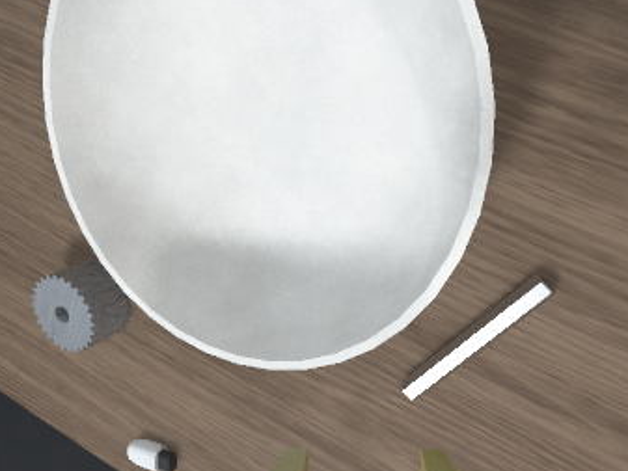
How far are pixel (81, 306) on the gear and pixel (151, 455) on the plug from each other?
As the crow flies, pixel (81, 306) on the gear to pixel (151, 455) on the plug is 89 millimeters.
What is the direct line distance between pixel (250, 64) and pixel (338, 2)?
From pixel (250, 64) to pixel (338, 2) it is 40 millimeters.
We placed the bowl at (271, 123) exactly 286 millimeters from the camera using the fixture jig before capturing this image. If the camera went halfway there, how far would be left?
Going by the figure you gave, it's 143 millimeters.
